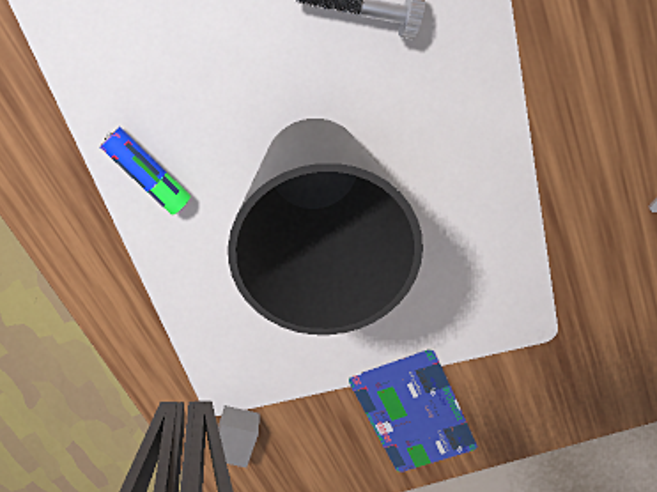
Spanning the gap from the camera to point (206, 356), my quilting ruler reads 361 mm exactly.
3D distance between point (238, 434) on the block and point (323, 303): 156 mm.
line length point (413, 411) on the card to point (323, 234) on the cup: 152 mm.
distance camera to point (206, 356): 361 mm.
